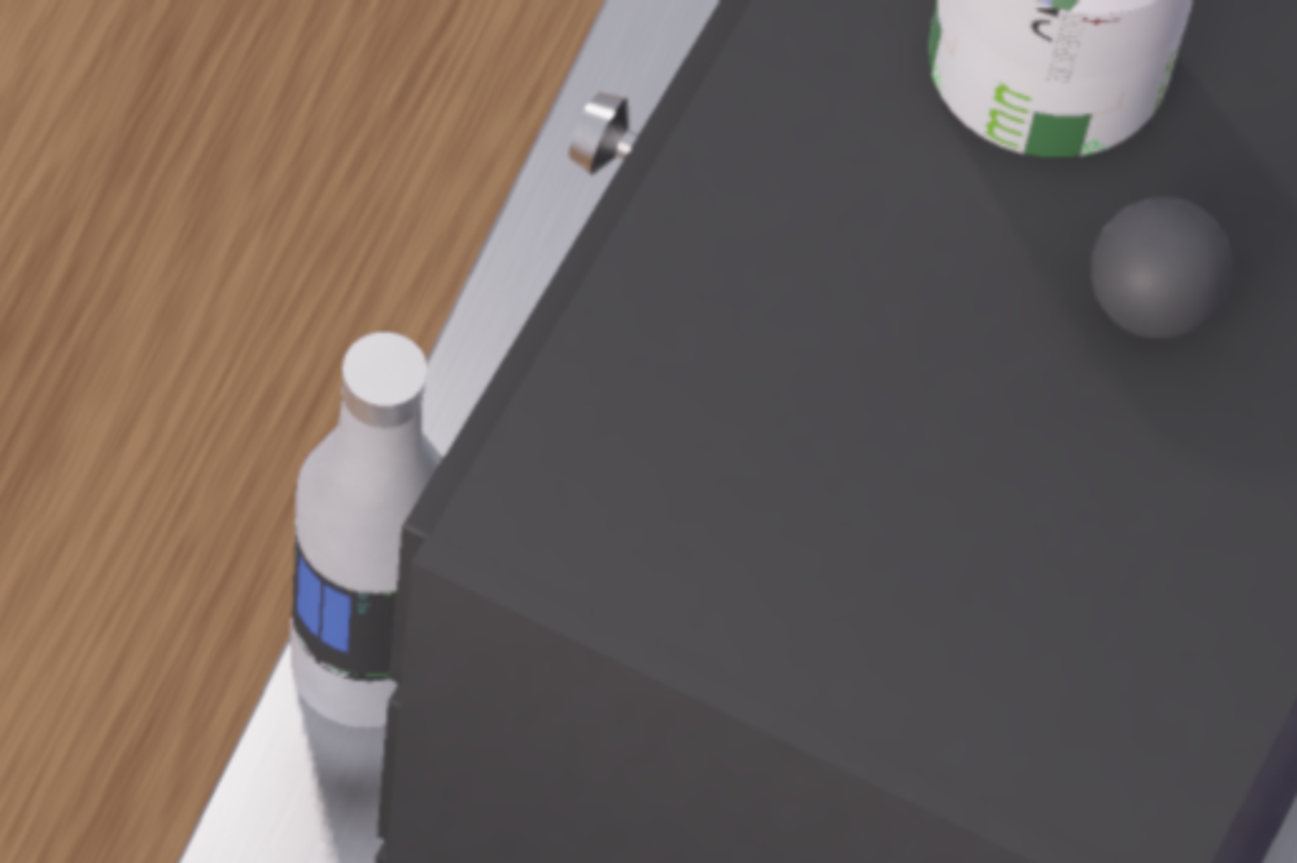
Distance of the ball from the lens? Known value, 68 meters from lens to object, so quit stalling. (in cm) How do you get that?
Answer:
68 meters can't be right, so I'll go by the picture.
Physical size ≈ 4.2 cm
Edges: (1112, 317), (1212, 217)
Size in pixels = √((1212 - 1112)² + (317 - 217)²) = 141 px
Focal length ≈ 5360 px
Distance = focal length × physical size / size in pixels = 5360 × 4.2 / 141 = 159.7 cm
